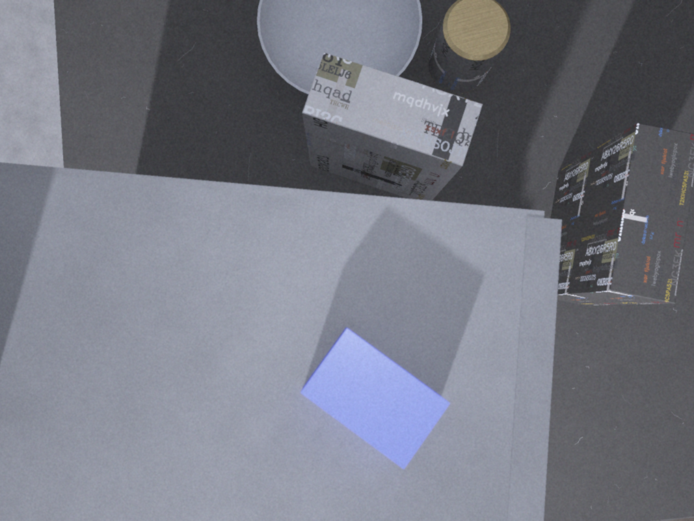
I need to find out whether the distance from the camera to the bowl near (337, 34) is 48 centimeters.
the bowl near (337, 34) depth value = 77 centimeters
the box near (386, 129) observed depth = 55 centimeters
